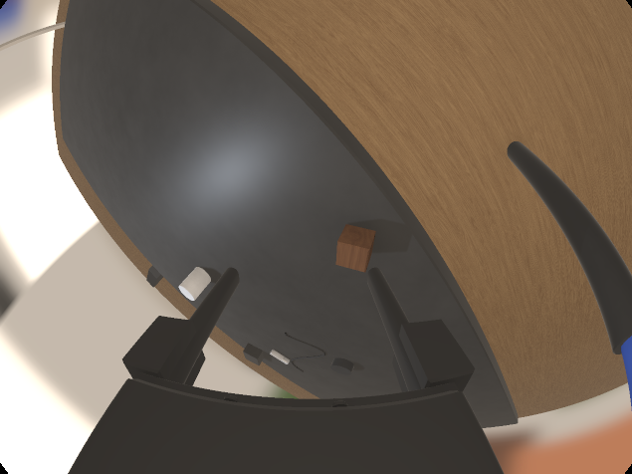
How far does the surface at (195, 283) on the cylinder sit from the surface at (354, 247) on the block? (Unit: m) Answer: 0.317
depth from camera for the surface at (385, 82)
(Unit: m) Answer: 0.765
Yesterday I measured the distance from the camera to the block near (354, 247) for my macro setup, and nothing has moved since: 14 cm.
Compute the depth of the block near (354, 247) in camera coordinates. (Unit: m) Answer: 0.14
